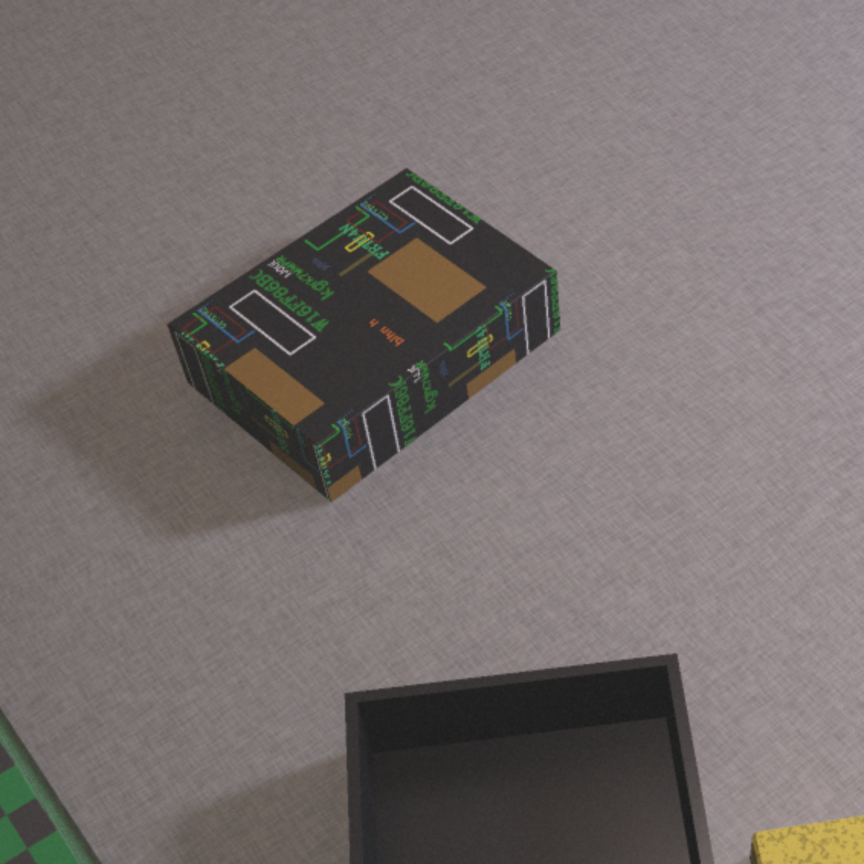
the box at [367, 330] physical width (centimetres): 21.9
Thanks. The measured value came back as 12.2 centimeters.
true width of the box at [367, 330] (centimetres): 12.2
